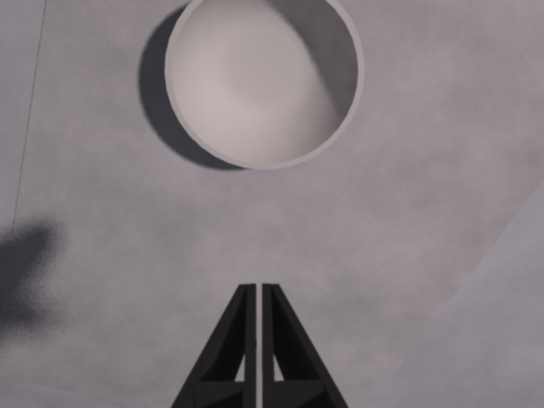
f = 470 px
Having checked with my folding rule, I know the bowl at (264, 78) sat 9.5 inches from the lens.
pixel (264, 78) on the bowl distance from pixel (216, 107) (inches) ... 1.1
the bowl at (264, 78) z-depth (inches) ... 9.5
